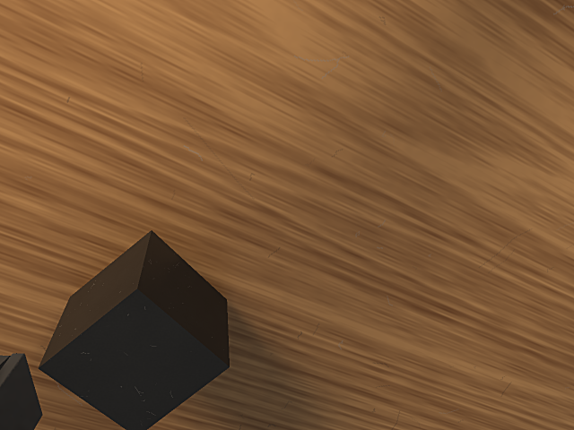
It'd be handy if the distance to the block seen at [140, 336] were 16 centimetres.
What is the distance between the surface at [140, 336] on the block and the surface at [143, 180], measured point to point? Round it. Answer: 7 centimetres
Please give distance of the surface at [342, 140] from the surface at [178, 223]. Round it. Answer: 8 centimetres
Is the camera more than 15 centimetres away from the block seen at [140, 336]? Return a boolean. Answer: True
